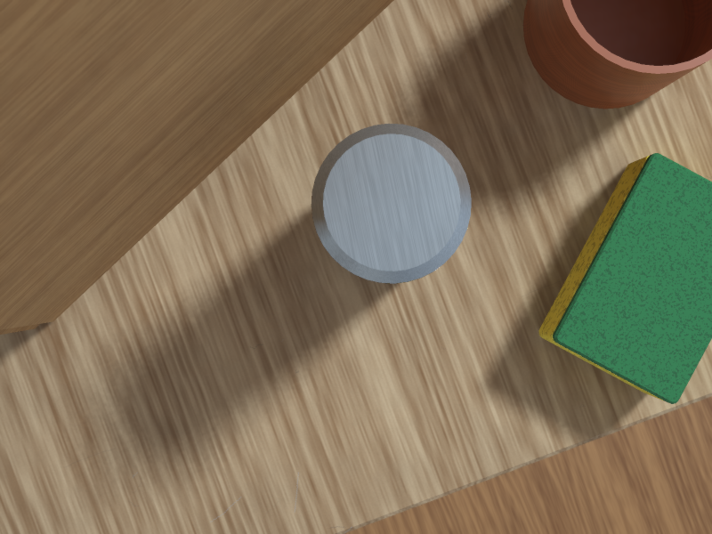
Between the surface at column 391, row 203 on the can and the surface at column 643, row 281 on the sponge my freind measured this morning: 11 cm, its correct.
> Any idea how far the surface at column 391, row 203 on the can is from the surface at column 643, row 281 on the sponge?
11 cm
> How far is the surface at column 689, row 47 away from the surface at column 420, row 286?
11.9 cm
